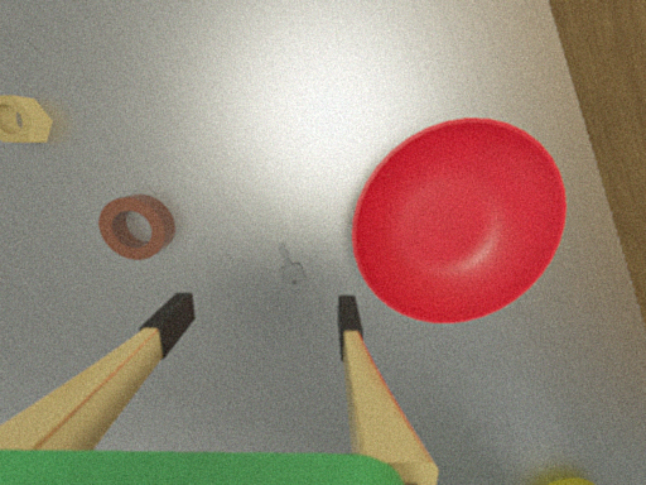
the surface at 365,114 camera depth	23.7 centimeters
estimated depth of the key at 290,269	27.4 centimeters
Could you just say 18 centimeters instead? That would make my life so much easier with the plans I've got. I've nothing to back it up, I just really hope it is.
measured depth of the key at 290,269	27.4 centimeters
